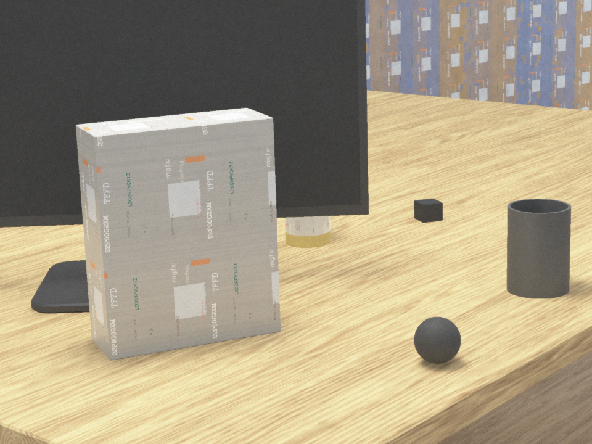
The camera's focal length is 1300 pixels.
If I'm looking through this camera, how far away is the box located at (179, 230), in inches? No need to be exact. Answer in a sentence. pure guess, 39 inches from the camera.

Its depth is about 48 inches.

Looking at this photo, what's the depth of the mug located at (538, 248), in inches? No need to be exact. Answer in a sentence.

It's roughly 53 inches from the lens.

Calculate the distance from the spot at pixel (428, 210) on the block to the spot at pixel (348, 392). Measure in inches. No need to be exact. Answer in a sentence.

It comes to 23 inches.

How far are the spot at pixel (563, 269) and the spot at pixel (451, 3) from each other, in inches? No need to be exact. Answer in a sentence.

I'd say 170 inches.

